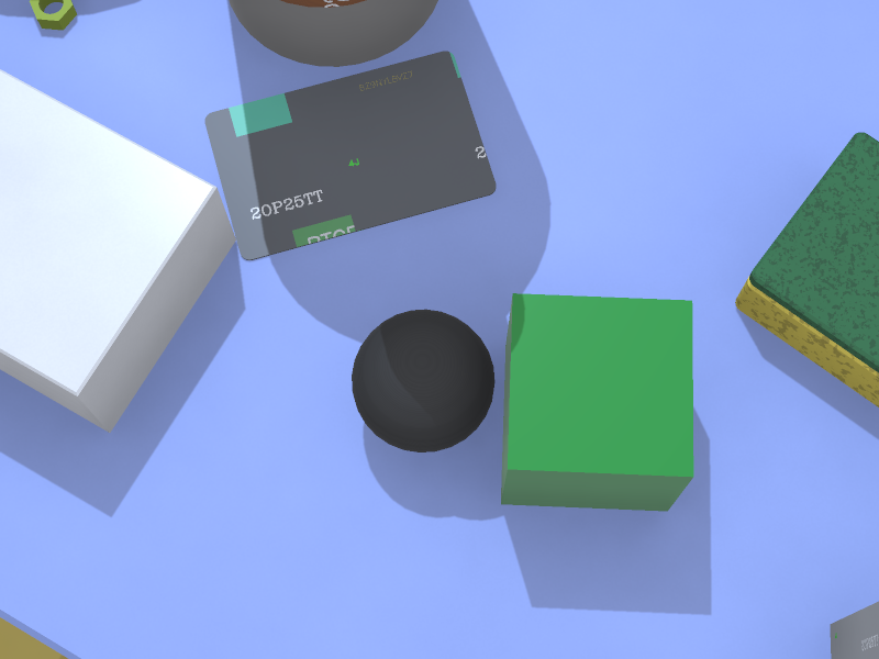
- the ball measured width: 42 mm
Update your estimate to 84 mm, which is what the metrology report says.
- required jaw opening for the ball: 84 mm
